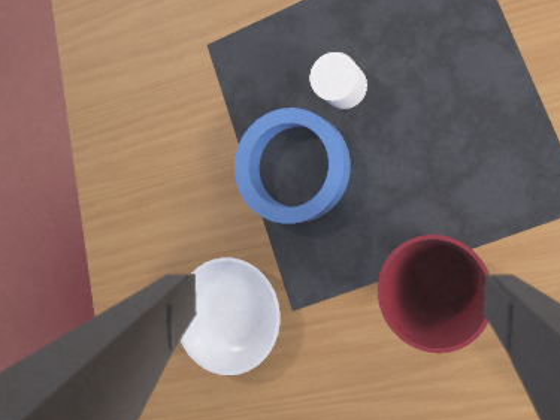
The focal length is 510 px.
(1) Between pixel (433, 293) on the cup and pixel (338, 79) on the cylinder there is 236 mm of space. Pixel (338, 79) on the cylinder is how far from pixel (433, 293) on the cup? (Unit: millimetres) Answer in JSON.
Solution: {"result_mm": 236}
